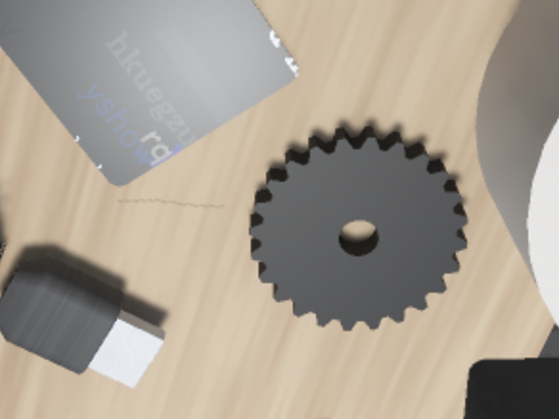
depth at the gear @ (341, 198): 9 inches.
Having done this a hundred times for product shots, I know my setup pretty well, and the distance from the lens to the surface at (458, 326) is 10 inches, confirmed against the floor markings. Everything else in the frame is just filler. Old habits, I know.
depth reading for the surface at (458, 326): 10 inches.
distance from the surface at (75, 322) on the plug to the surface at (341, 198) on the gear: 2.8 inches.
